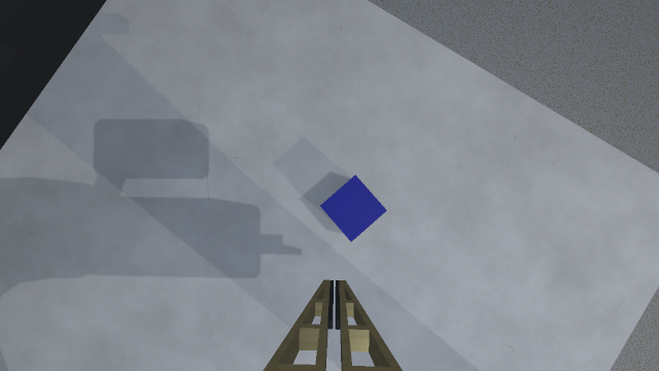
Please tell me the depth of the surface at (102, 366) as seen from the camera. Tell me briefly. The depth is 19.8 centimetres.
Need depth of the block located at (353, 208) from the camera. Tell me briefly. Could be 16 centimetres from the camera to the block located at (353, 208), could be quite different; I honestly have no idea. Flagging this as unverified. The block located at (353, 208) sits about 16.8 centimetres away.
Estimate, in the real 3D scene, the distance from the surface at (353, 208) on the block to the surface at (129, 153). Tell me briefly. roughly 19.6 centimetres
